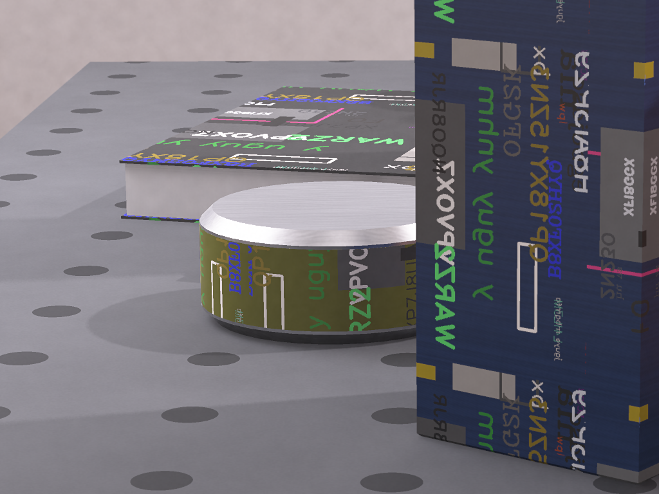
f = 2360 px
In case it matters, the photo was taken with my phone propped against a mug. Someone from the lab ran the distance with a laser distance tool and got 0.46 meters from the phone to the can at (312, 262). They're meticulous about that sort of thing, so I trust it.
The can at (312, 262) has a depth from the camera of 0.46 meters.
